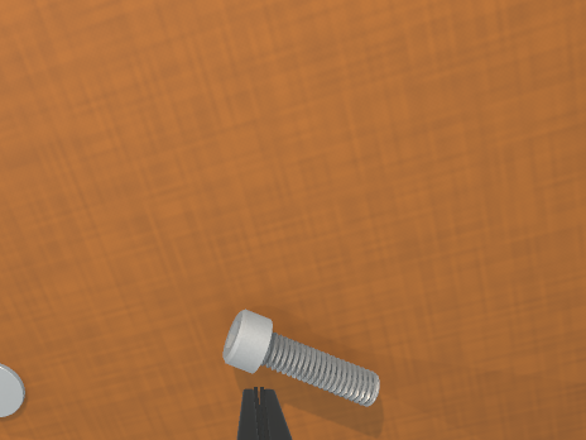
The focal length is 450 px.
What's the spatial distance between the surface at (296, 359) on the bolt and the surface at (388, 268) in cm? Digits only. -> 4.3
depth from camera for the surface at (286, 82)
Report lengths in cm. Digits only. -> 13.6
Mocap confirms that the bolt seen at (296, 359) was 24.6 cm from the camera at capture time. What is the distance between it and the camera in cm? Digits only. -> 24.6
